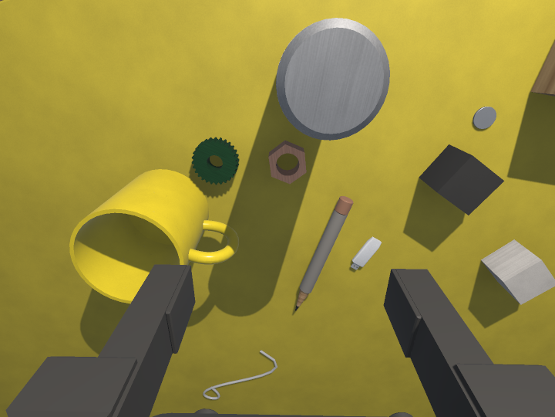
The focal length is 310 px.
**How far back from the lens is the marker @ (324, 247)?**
about 32 centimeters

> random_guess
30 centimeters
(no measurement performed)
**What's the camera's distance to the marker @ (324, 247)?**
about 32 centimeters

